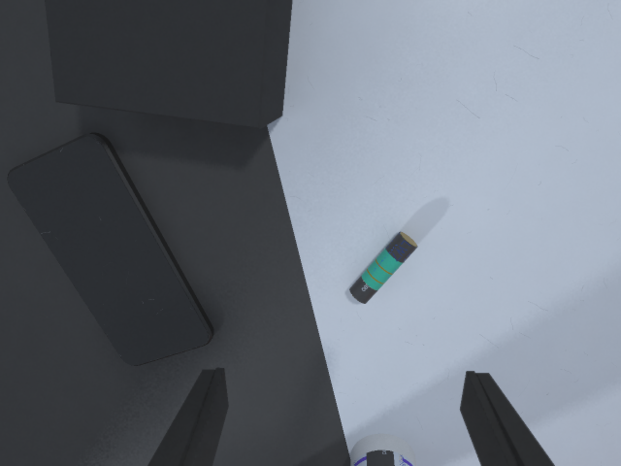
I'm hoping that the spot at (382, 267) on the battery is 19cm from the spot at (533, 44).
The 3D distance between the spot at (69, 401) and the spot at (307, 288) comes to 22.7cm.
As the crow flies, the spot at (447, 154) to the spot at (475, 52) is 5.4cm.
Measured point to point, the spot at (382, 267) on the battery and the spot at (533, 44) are 14.3cm apart.
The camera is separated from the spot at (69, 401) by 34.2cm.
